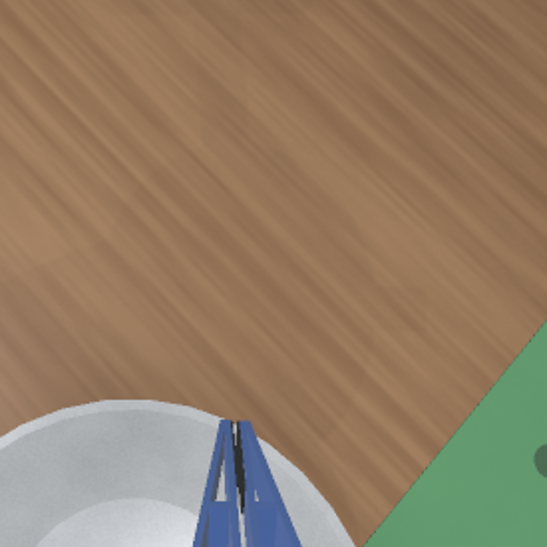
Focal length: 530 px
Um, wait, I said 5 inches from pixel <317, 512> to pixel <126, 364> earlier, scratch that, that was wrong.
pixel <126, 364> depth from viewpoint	7 inches
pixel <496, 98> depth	9 inches
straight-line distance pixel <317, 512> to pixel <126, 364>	3 inches
